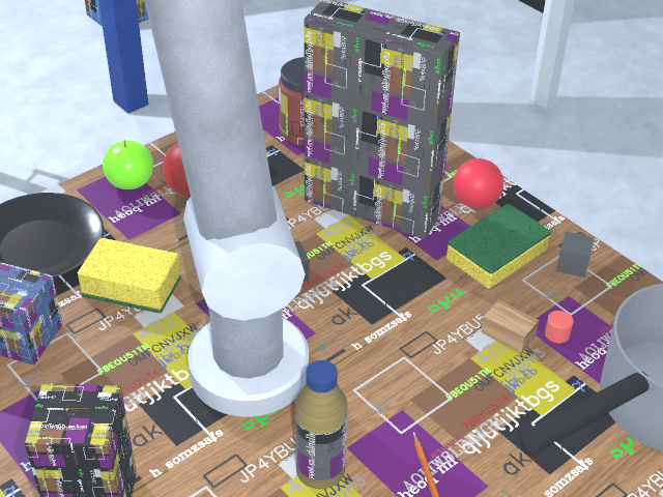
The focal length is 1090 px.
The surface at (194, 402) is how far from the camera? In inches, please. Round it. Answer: 47 inches
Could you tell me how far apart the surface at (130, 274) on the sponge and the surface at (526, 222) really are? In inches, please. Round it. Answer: 20 inches
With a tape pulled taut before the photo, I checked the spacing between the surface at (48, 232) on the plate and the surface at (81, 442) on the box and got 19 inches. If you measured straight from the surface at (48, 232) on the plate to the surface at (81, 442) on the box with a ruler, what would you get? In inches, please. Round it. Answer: 19 inches
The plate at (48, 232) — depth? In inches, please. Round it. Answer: 56 inches
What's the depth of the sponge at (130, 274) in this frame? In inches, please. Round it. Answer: 51 inches
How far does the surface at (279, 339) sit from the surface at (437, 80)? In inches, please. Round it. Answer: 14 inches
